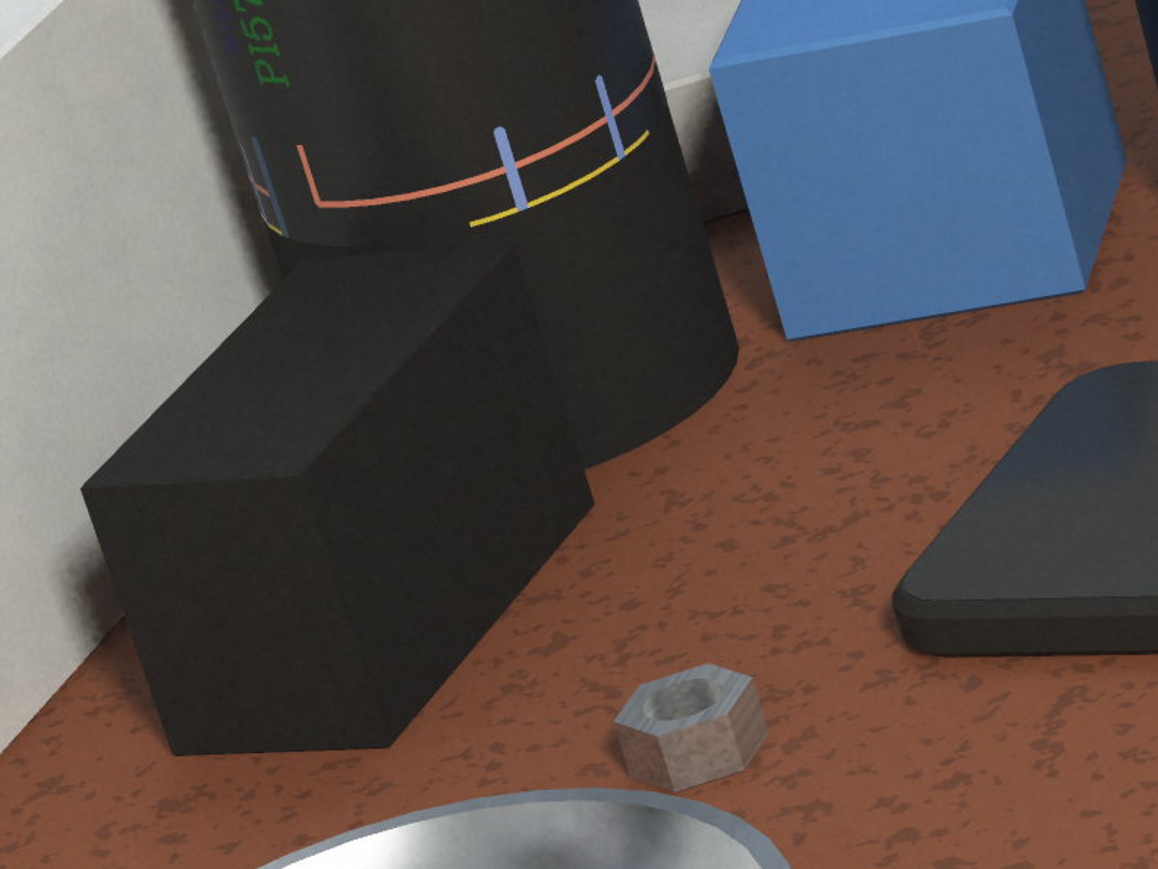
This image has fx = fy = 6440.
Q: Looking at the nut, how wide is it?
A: 1.8 cm.
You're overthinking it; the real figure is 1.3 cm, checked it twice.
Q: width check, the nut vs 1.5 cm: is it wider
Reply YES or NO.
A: NO.
